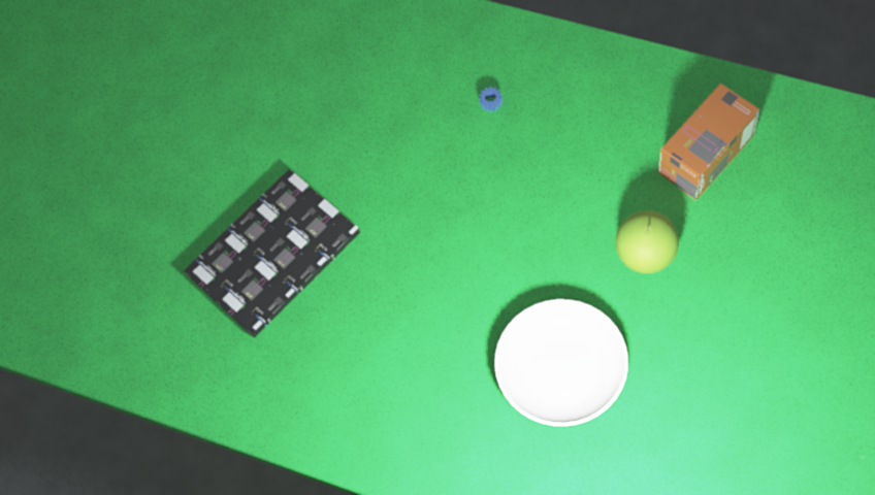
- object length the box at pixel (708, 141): 14 centimeters
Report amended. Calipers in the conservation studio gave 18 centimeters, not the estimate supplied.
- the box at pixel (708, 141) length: 18 centimeters
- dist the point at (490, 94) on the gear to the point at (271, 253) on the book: 48 centimeters
